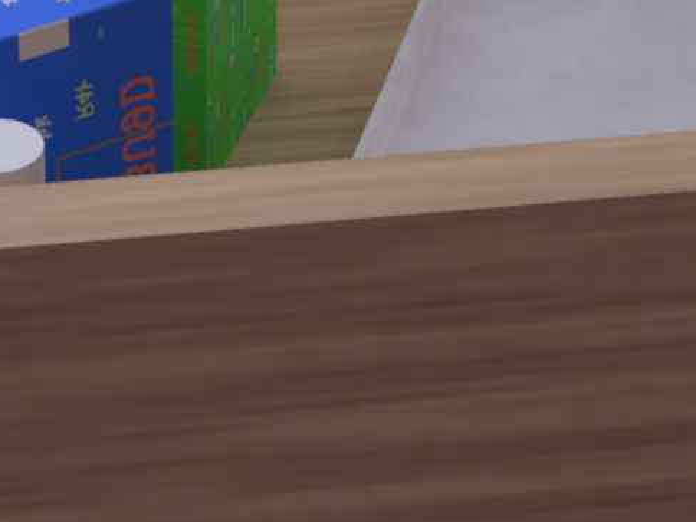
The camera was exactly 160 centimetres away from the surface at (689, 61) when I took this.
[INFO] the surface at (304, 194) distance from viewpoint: 71.4 centimetres
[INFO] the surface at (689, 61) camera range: 160 centimetres
